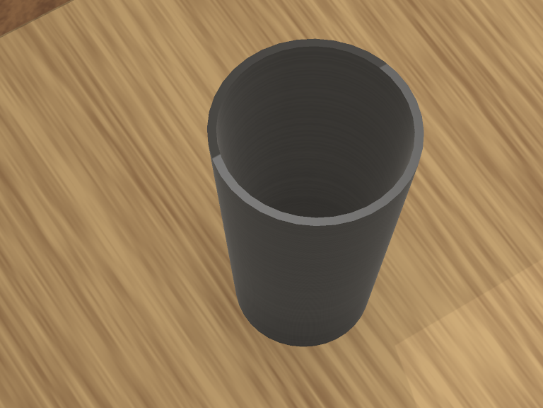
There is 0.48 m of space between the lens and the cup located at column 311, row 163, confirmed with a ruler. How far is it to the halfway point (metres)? It works out to 0.24 m.
